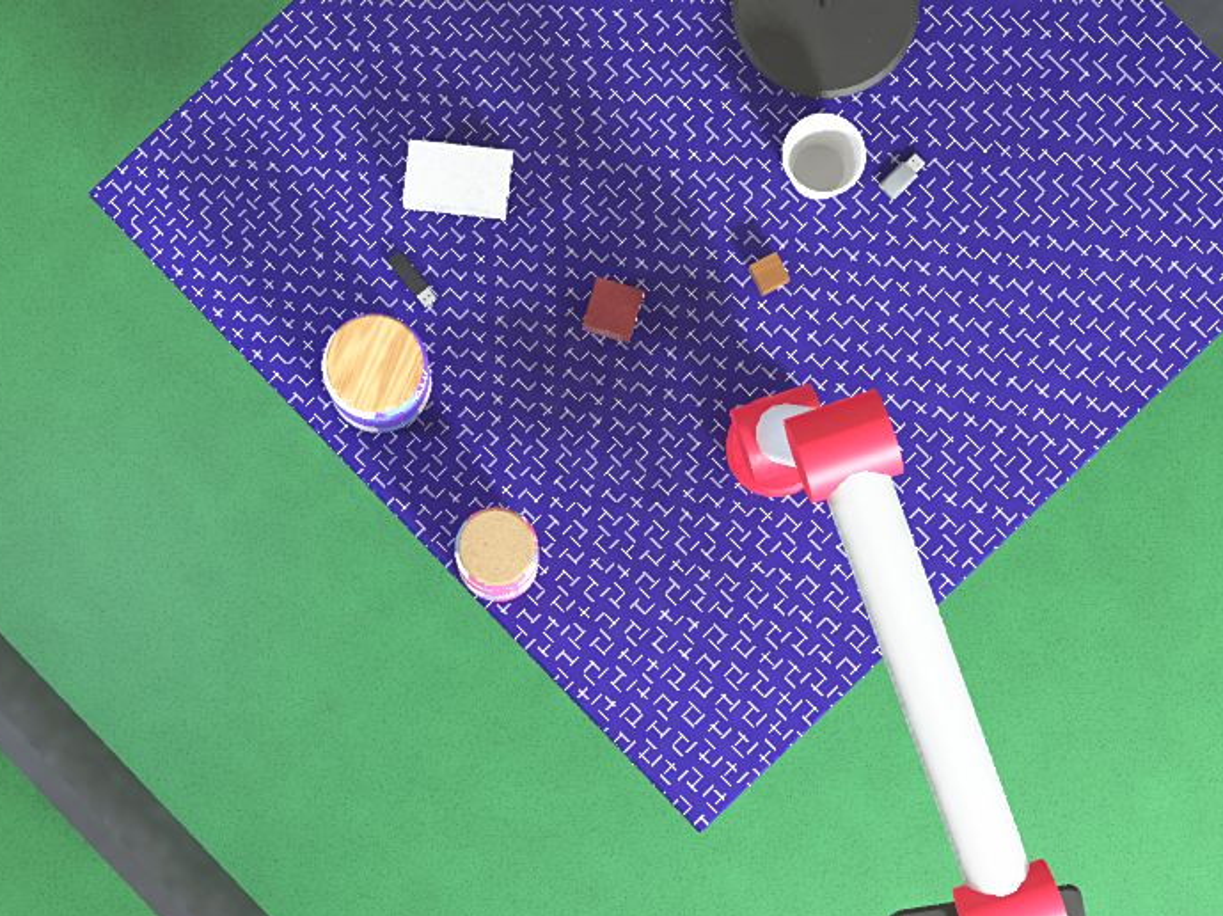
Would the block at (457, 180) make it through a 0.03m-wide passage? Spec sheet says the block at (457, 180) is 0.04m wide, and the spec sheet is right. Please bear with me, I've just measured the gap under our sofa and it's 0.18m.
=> No.
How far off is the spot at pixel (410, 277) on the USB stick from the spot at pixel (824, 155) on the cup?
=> 0.26m
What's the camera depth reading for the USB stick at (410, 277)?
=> The depth is 2.76m.
